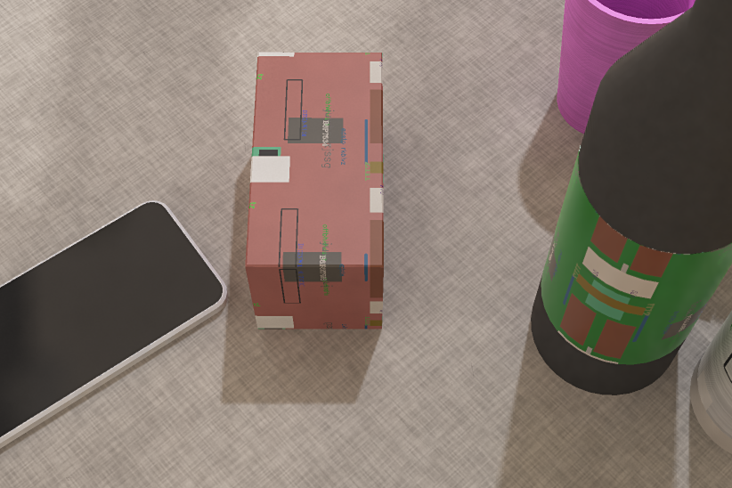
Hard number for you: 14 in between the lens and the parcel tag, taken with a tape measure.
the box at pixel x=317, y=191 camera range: 21.4 in.
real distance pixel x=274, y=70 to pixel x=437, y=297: 5.7 in.
